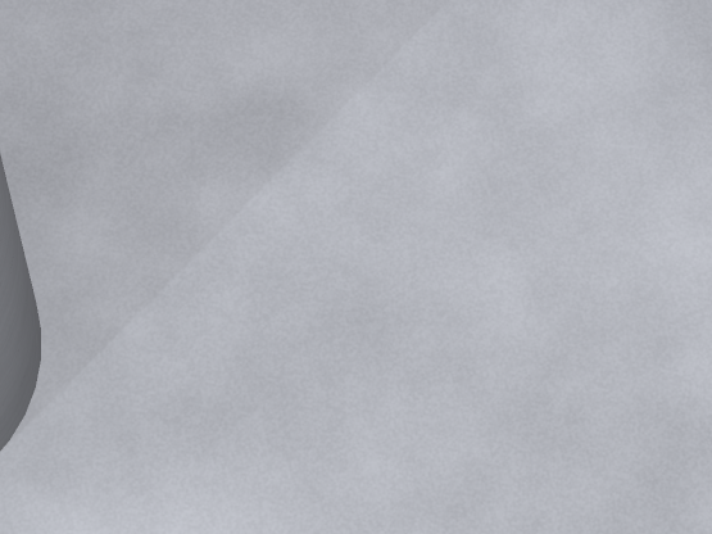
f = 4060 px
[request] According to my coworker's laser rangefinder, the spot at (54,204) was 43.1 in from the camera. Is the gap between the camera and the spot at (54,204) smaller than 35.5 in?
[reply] No
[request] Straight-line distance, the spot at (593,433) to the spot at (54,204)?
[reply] 6.2 in
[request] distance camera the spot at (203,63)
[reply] 43.6 in
